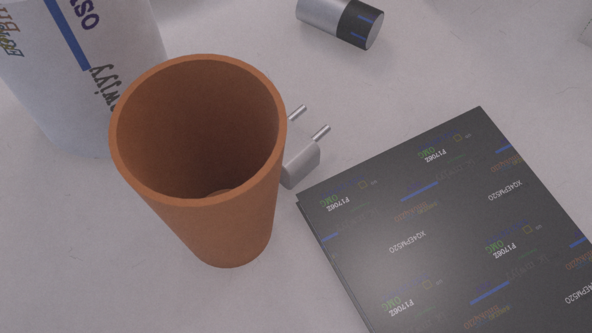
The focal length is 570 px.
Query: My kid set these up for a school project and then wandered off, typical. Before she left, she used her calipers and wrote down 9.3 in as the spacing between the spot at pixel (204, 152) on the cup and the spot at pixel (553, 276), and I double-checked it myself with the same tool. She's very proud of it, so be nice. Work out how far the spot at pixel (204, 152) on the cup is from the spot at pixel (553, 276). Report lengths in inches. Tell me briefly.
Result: 9.3 in, going by the figure you gave.
